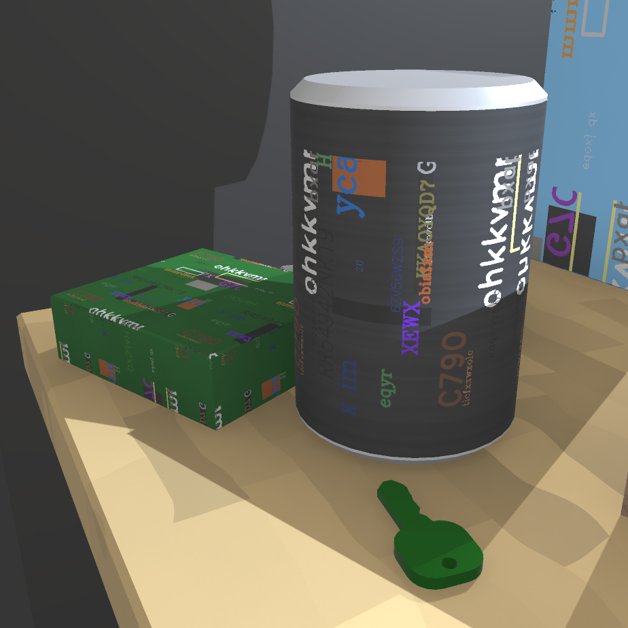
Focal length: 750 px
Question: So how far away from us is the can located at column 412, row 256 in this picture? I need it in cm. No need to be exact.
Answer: 20 centimetres

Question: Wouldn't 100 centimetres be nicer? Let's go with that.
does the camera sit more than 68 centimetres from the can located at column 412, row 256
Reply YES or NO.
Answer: NO

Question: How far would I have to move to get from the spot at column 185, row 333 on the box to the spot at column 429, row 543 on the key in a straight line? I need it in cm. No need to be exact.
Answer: 11 centimetres

